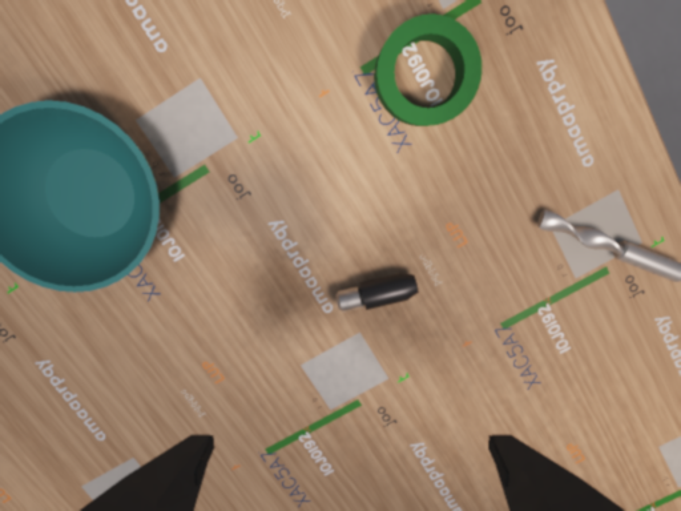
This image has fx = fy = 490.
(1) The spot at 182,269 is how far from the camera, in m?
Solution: 0.263 m.
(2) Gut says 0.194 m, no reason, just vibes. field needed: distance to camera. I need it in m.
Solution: 0.263 m.
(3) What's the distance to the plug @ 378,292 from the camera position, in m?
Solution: 0.252 m.
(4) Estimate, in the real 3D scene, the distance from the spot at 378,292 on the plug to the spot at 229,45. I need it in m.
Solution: 0.142 m.
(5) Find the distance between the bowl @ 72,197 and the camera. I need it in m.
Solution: 0.249 m.
